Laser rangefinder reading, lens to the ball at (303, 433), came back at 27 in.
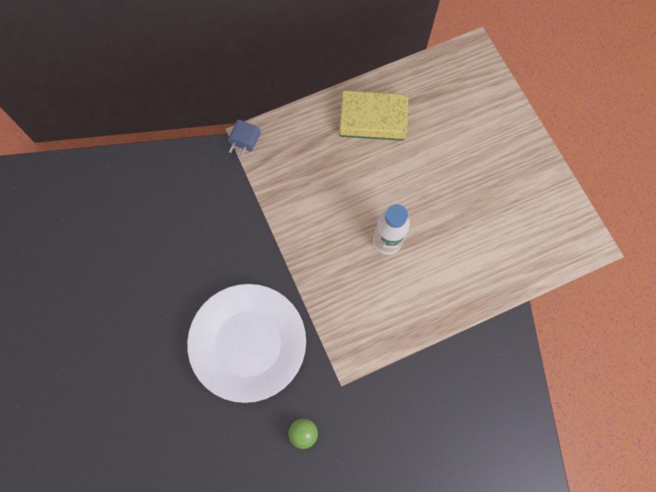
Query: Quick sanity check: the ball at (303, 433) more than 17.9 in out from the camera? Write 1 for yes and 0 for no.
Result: 1
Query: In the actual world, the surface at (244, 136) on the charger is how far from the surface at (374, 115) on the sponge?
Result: about 6.8 in
